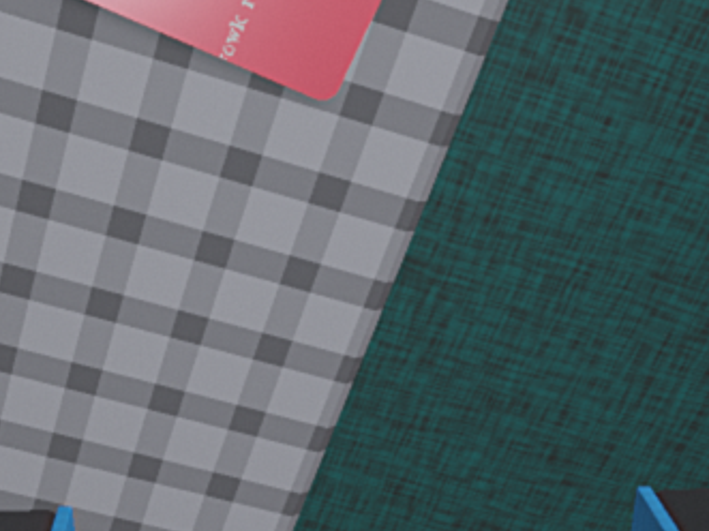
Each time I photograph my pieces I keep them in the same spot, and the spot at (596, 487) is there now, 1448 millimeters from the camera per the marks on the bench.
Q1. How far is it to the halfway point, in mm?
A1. 724 millimeters.

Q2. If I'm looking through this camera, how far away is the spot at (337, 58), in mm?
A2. Around 199 millimeters.

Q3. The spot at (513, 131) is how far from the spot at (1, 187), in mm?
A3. Around 1072 millimeters.

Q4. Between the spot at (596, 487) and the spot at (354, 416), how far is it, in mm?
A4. Around 358 millimeters.

